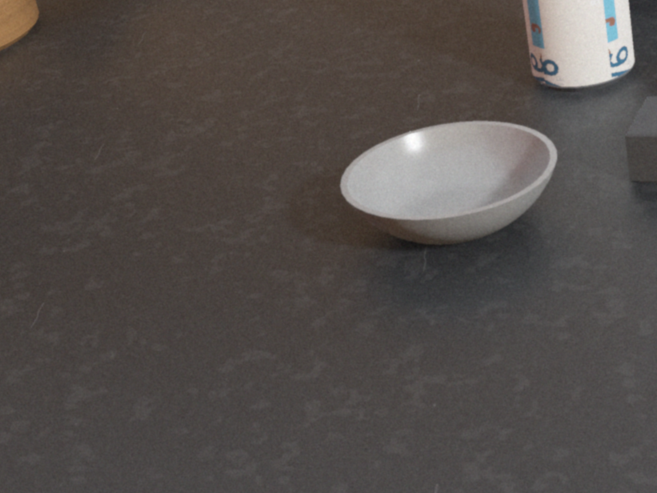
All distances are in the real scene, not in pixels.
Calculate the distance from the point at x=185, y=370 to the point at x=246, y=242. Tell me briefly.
It comes to 0.108 m.

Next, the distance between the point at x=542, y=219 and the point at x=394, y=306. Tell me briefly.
My estimate is 0.088 m.

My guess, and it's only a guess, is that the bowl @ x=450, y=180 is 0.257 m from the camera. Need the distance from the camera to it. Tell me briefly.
0.759 m from the camera.

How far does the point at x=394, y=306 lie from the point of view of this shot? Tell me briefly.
About 0.677 m from the camera.

